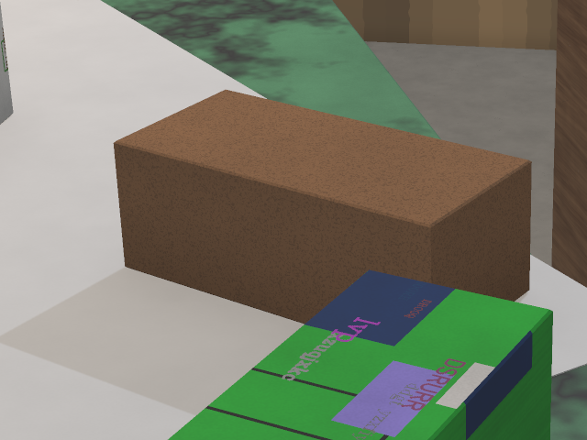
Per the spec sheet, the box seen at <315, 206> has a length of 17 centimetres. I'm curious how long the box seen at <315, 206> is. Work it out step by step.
True size = 17.0 cm (from the question)
No estimate is needed, so the answer is 17.0 cm.
